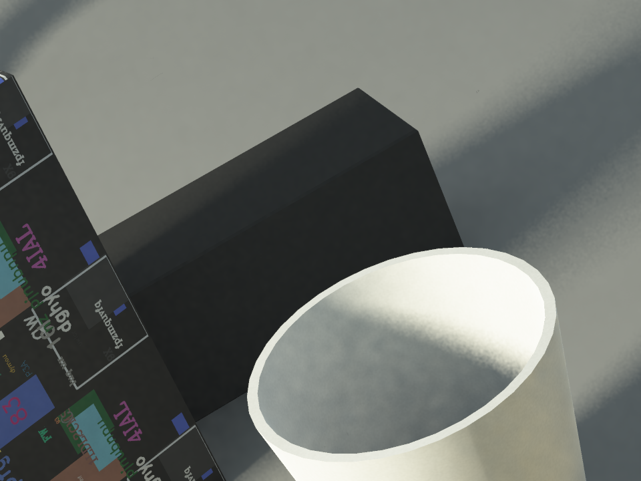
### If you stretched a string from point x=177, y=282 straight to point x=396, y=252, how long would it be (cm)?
8.2

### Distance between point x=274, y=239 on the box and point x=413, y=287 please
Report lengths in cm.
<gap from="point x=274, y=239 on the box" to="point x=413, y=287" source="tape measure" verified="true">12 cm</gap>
12

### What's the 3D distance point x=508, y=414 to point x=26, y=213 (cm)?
17.3

